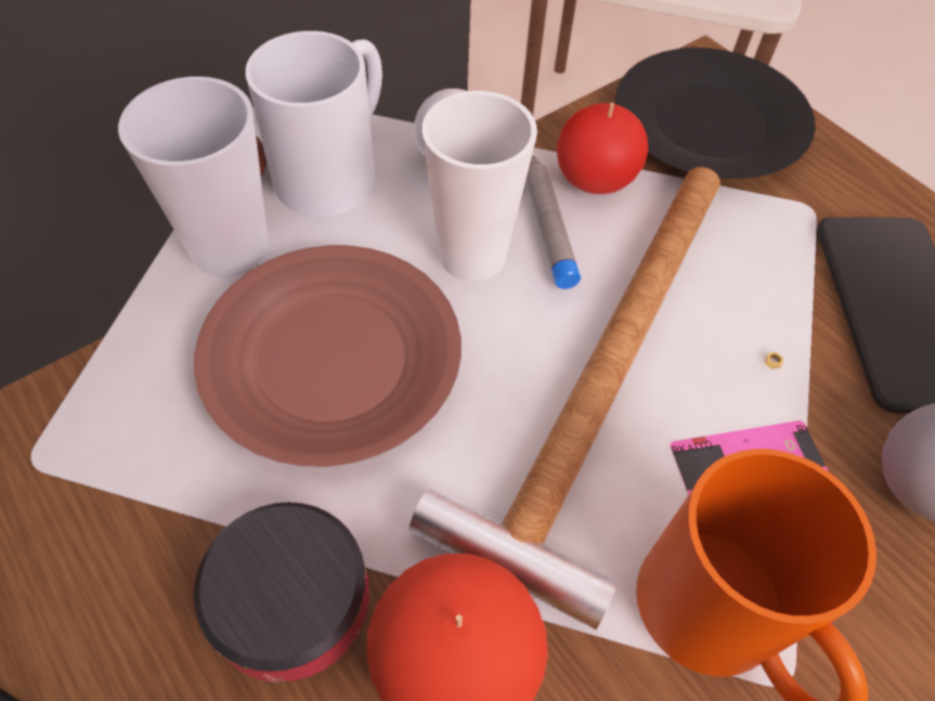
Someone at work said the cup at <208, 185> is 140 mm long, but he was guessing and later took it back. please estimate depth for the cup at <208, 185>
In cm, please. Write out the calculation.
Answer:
Physical span ≈ 12.2 cm
Endpoints: (162, 82), (264, 254)
Span in pixels = sqrt((264 - 162)^2 + (254 - 82)^2) = 200 px
Focal length ≈ 770 px
Depth = focal length * physical span / span in pixels = 770 * 12.2 / 200 = 47.0 cm
